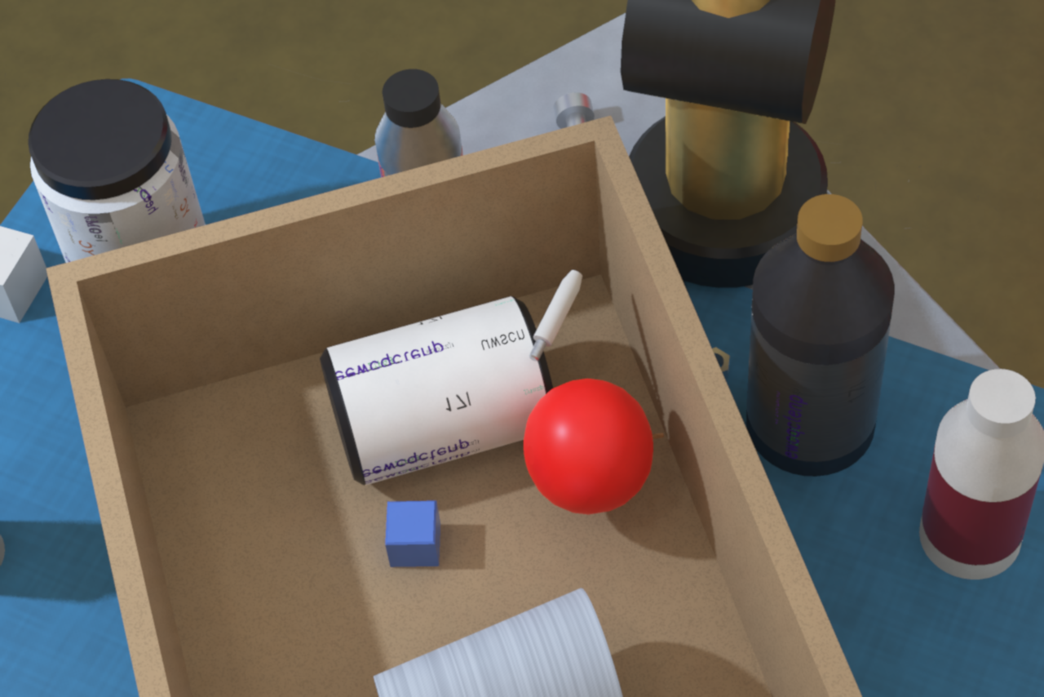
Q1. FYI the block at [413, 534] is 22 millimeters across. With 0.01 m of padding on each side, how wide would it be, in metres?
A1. 0.042 m

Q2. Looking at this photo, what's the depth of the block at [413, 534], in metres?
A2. About 0.875 m

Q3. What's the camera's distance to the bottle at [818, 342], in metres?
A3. About 0.824 m

